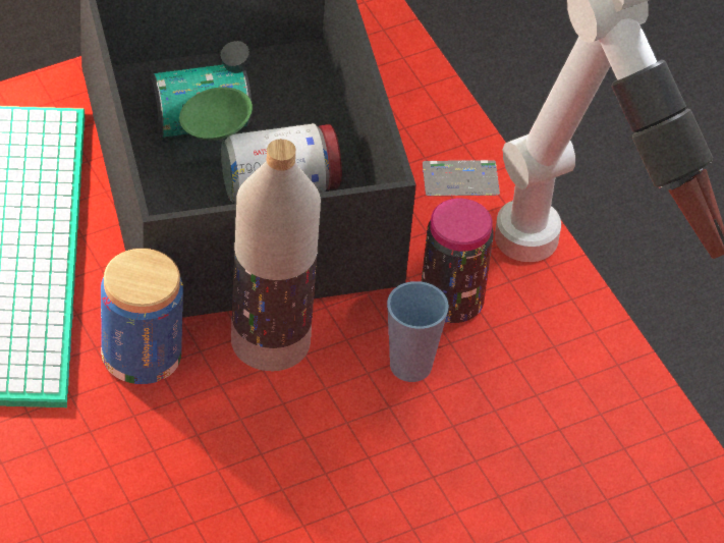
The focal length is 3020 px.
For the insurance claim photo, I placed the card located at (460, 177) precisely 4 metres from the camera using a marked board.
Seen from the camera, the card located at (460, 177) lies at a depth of 4 metres.
